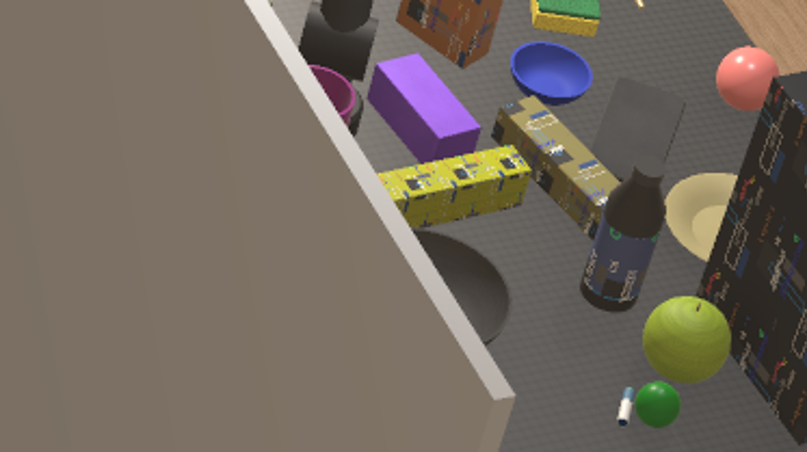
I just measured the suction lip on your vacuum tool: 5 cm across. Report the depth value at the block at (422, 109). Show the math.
True size ≈ 12.1 cm
Edges: (381, 62), (458, 154)
Size in the image = √((458 - 381)² + (154 - 62)²) = 120 px
Focal length ≈ 4010 px
Depth = focal length × true size / size in the image = 4010 × 12.1 / 120 = 404.3 cm
